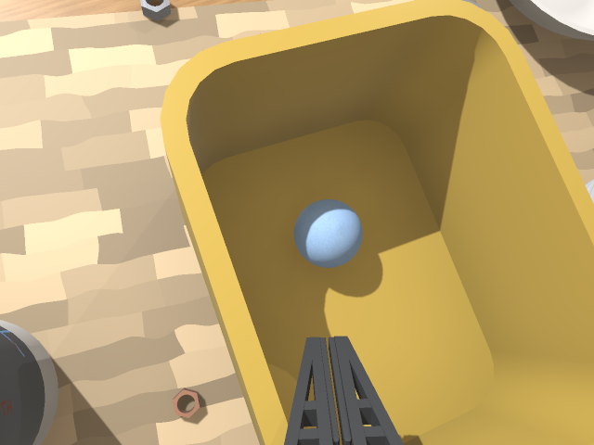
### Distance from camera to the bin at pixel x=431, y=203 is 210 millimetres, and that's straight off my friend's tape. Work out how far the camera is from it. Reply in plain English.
I'll go with the given 210 millimetres.

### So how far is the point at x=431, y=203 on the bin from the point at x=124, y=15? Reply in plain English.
I get 166 millimetres.

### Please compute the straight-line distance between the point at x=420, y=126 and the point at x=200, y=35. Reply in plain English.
It comes to 111 millimetres.

